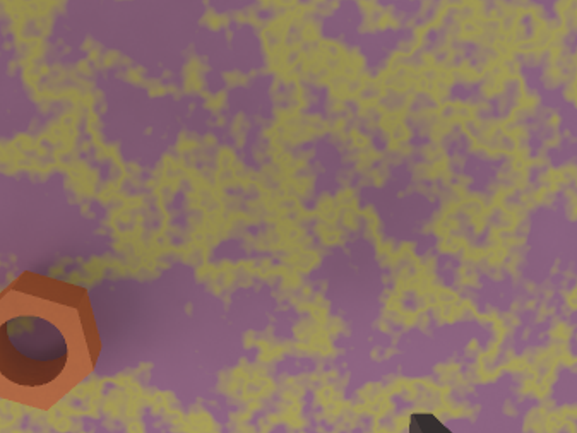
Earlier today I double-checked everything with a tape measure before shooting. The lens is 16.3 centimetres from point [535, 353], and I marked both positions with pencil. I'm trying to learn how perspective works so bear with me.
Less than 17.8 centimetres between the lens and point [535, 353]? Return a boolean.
true
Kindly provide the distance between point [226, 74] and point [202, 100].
It comes to 0.6 centimetres.
